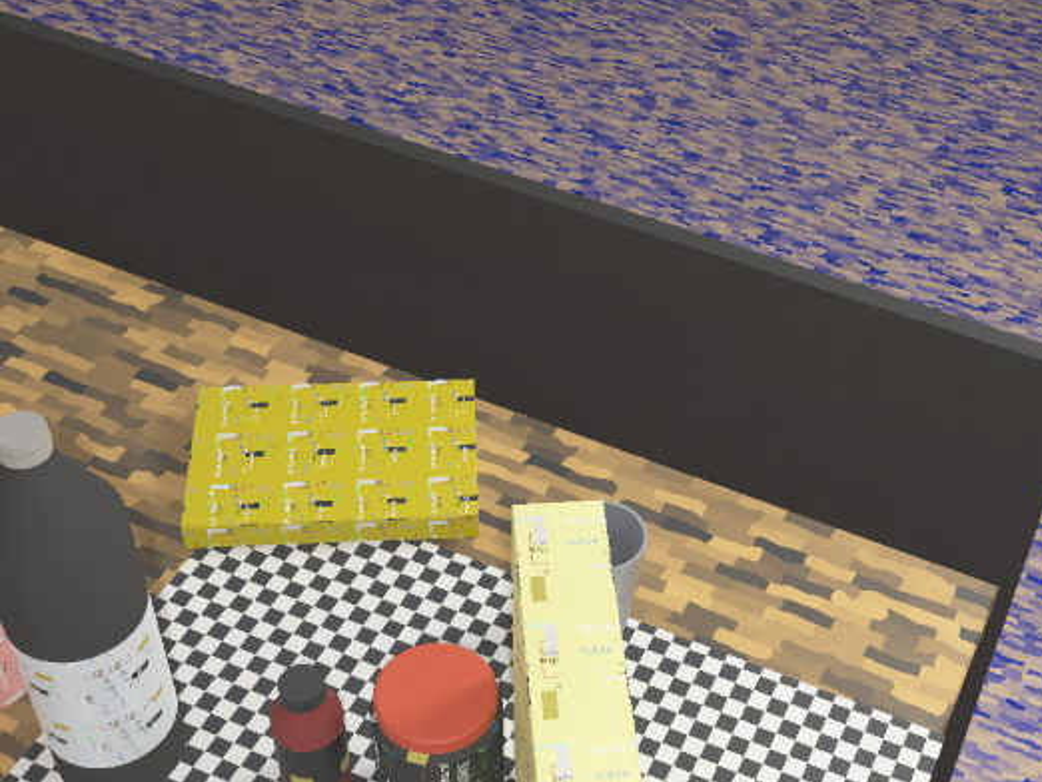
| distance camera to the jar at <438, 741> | 998 millimeters. |
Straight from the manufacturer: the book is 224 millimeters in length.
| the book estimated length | 224 millimeters. |
